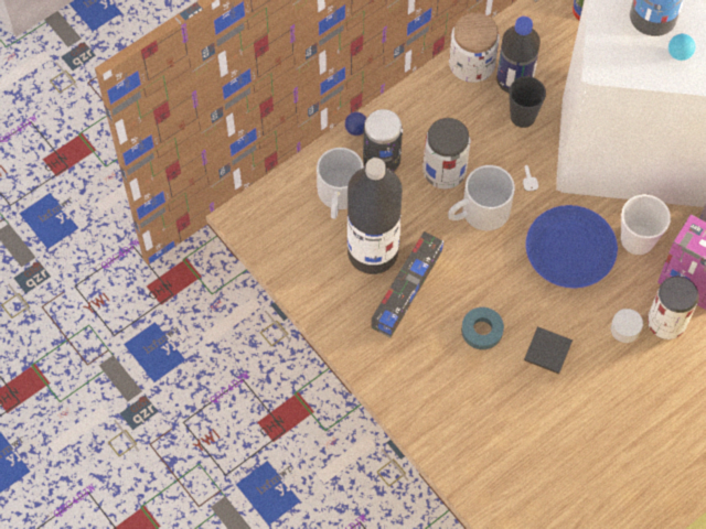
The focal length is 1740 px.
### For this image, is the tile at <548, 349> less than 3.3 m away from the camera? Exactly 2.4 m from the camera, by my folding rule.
Yes

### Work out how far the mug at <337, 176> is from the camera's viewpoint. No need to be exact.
The camera is 2.5 m from the mug at <337, 176>.

